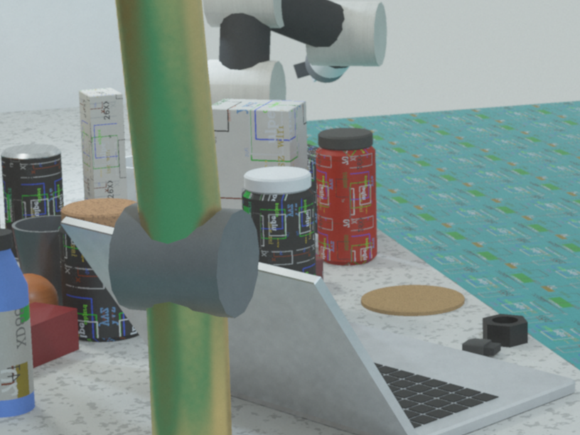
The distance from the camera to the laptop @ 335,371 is 5 ft.
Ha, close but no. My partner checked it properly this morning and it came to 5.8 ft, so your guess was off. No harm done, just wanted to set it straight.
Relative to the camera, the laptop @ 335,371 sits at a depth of 5.8 ft.
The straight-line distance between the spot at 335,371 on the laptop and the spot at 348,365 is 0.1 ft.
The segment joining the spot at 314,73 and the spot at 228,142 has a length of 1.9 ft.
